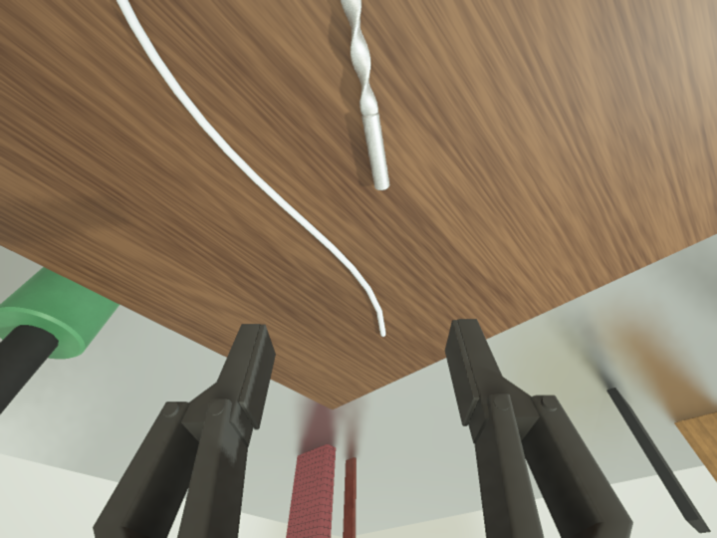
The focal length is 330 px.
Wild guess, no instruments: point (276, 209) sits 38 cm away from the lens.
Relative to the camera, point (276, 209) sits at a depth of 27 cm.
